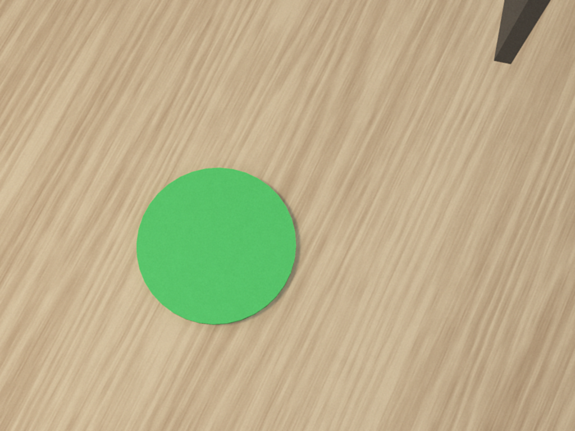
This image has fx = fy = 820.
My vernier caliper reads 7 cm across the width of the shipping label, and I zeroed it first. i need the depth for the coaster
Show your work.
True span ≈ 8.7 cm
Endpoints: (146, 210), (286, 281)
Span in pixels = √((286 - 146)² + (281 - 210)²) = 157 px
Distance from the camera = focal length · true span / span in pixels = 820 · 8.7 / 157 = 45.4 cm
